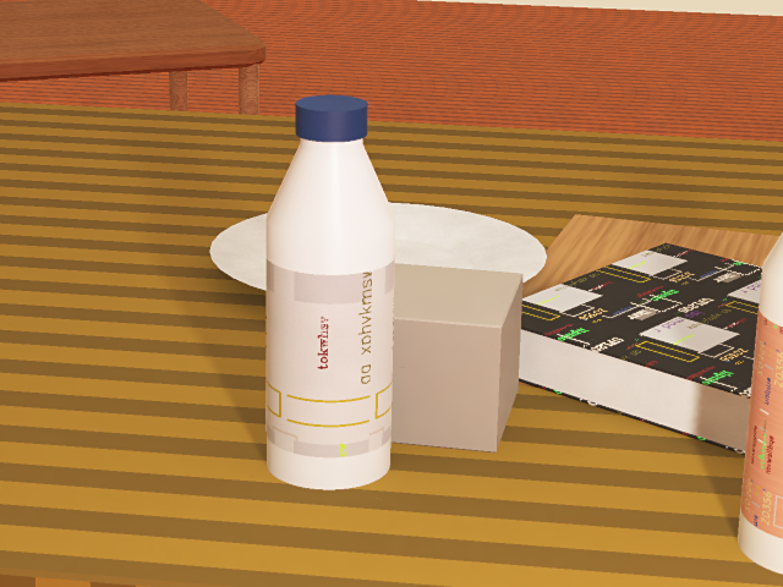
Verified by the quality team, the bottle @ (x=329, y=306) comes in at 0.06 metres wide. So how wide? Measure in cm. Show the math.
Physical size ≈ 6.0 cm (your figure)
There's nothing to calculate: the width is 6.0 cm.
